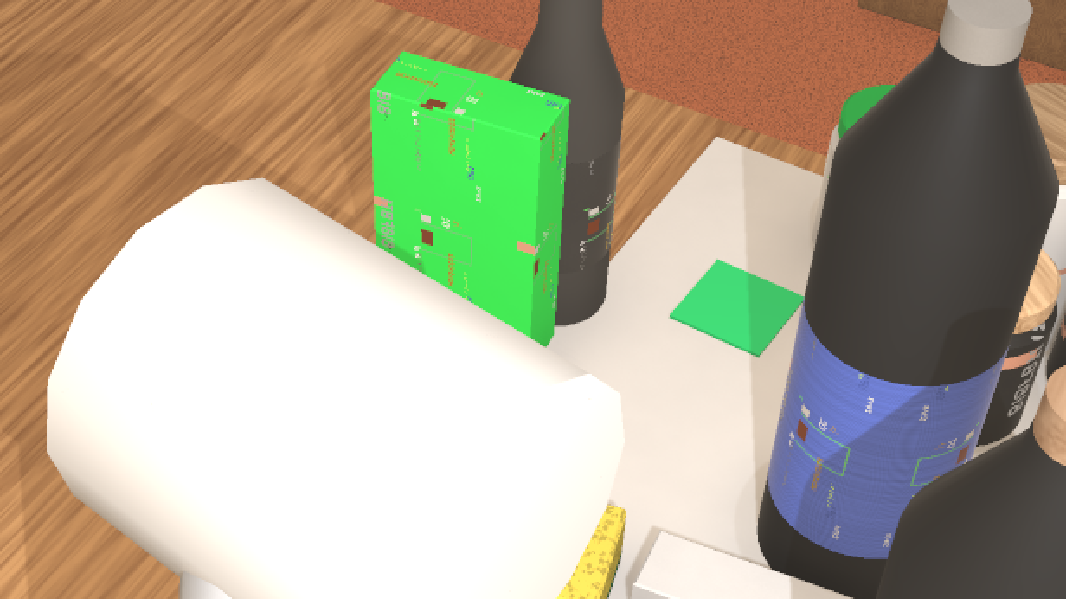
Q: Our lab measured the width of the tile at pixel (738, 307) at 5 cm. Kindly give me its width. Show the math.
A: Physical size = 5.0 cm (your figure)
No estimate is needed, so the answer is 5.0 cm.
